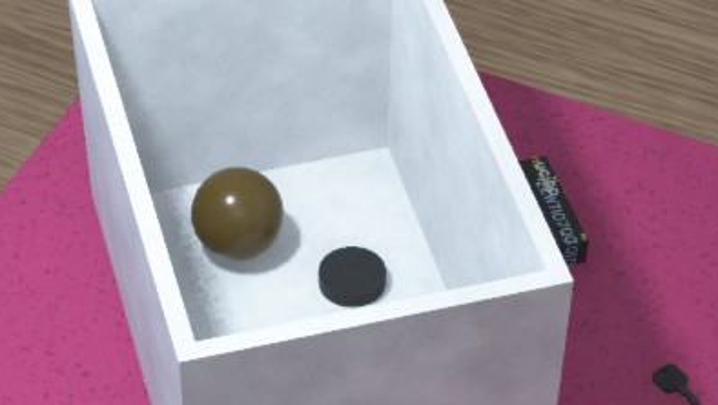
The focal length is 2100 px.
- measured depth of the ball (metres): 1.61
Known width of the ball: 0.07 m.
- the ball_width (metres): 0.07
